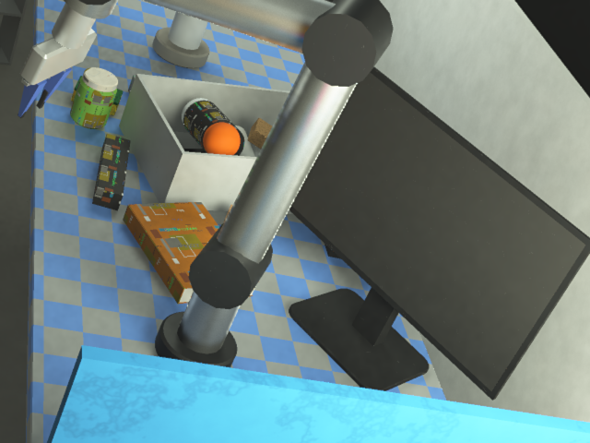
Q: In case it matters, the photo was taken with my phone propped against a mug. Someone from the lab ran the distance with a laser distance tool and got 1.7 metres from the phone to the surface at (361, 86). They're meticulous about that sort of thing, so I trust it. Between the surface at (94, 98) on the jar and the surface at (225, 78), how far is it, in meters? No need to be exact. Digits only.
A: 0.5
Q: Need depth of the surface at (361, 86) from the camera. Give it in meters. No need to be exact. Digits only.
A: 1.7
